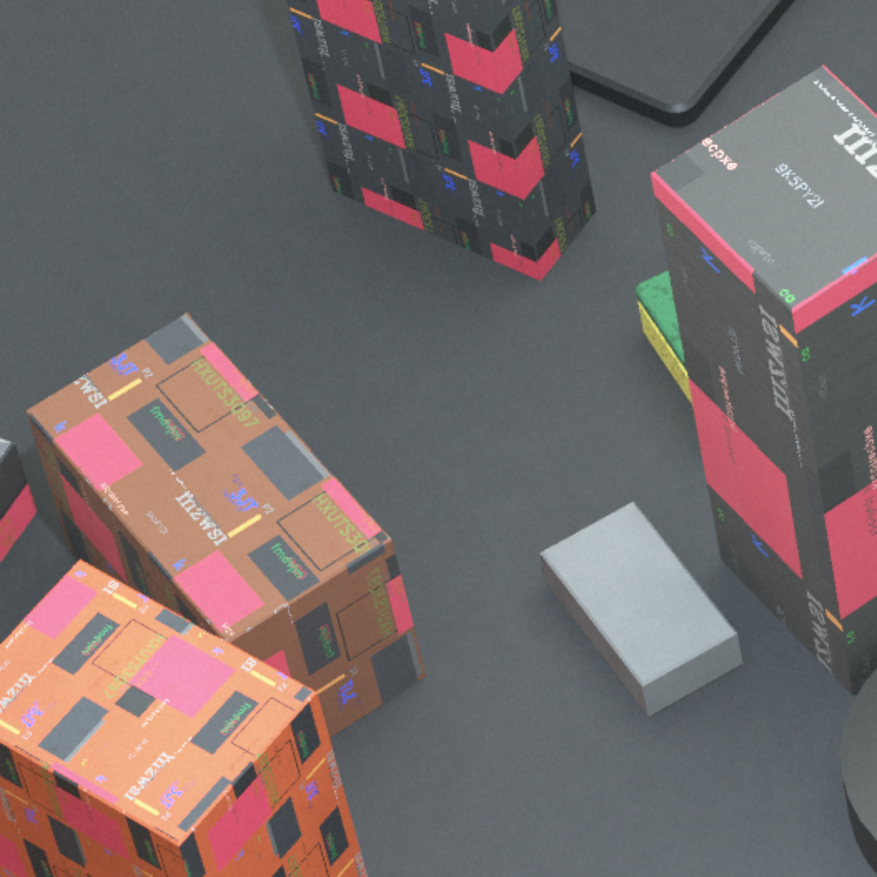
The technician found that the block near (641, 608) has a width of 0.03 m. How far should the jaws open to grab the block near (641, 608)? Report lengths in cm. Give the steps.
True size = 3.0 cm (your figure)
There's nothing to calculate: the width is 3.0 cm.
